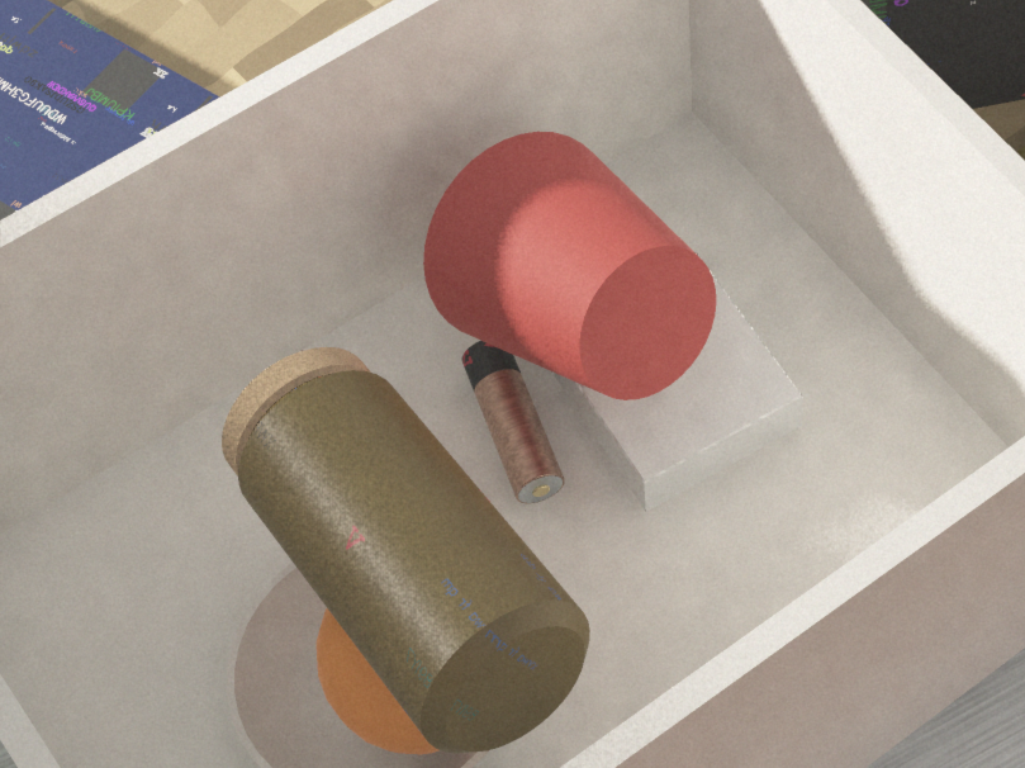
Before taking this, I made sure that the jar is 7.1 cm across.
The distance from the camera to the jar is 89.5 cm.
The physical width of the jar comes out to 7.1 cm.
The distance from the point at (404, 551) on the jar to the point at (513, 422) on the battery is 20.2 cm.
